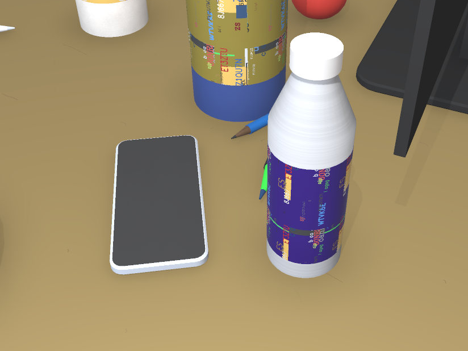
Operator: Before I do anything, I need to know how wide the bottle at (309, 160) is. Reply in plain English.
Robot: About 5.2 centimetres across.
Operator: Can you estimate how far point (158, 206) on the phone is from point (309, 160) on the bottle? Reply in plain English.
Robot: Somewhere around 16 centimetres.
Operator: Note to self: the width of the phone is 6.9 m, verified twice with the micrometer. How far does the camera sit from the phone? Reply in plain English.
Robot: Somewhere near 48.4 centimetres.
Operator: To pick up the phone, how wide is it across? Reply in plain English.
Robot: It looks closer to 6.9 centimetres, so I'd double-check that 6.9 m.
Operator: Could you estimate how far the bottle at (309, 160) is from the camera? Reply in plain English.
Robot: 37.4 centimetres.
